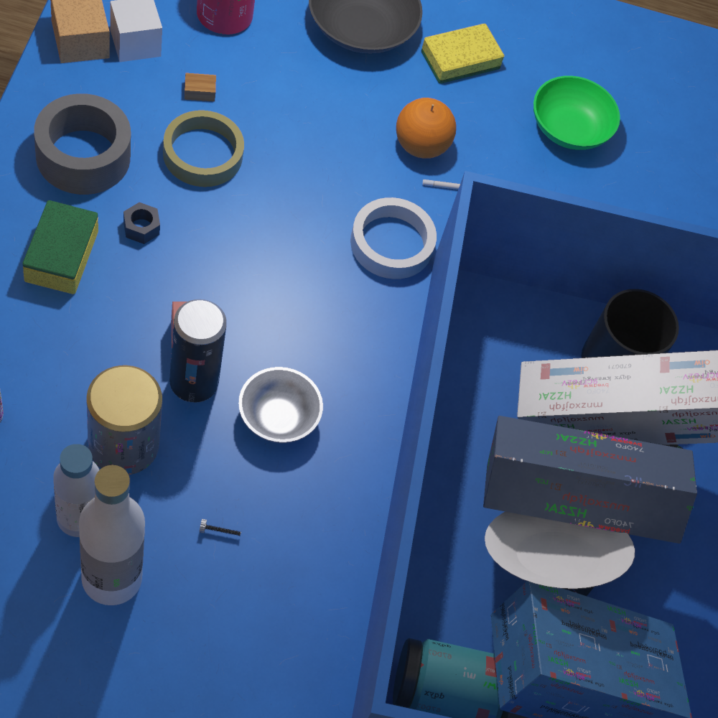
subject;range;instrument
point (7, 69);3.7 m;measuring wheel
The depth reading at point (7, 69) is 3.7 m.
